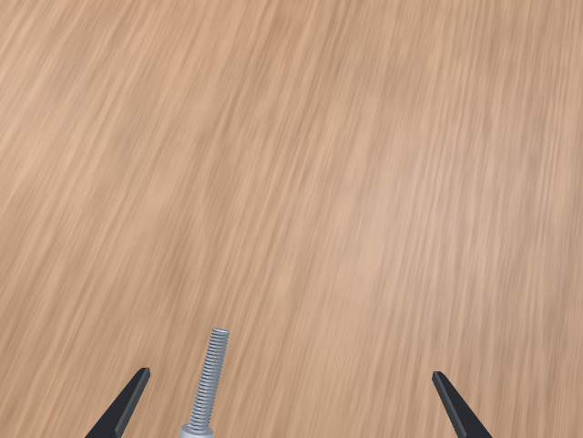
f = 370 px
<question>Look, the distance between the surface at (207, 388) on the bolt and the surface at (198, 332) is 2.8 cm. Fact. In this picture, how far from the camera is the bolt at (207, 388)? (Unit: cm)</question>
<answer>Approx. 17.7 cm.</answer>
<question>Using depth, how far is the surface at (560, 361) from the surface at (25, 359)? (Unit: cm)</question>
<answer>Approx. 29.6 cm.</answer>
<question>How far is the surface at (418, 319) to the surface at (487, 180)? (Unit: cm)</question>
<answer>Approx. 10.3 cm.</answer>
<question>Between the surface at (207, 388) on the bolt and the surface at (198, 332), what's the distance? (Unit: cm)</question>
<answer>2.8 cm.</answer>
